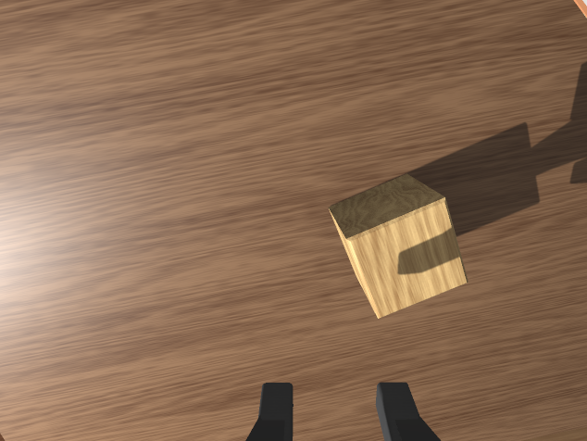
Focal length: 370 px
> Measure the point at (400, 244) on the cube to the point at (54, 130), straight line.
~15.2 cm
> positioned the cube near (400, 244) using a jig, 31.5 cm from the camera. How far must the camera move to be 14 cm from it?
17.5 cm
